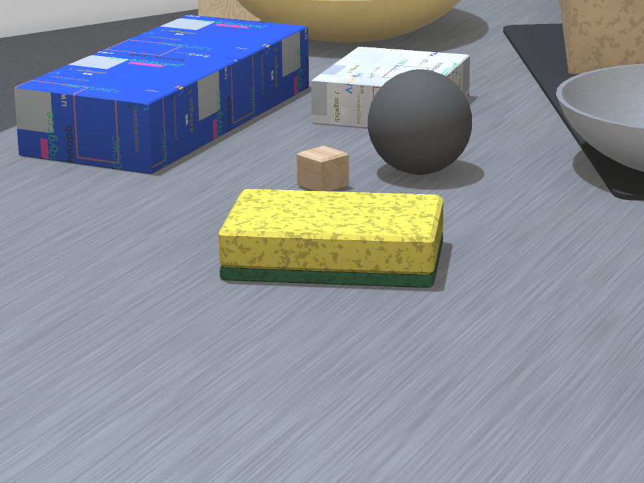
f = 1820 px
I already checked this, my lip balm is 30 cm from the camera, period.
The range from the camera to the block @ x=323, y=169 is 96 cm.
